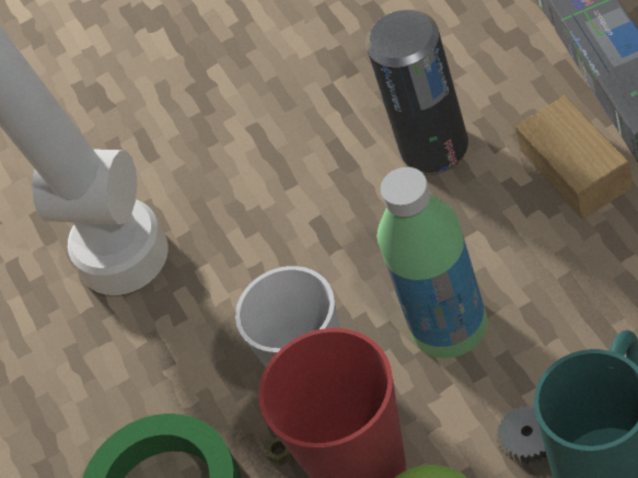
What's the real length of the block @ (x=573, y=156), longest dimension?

about 0.09 m

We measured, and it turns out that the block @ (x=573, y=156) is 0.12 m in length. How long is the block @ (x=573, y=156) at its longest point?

0.12 m

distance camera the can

about 1.86 m

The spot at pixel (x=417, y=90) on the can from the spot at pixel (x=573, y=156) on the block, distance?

about 0.17 m

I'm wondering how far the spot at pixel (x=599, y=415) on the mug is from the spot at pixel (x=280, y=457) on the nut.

about 0.31 m

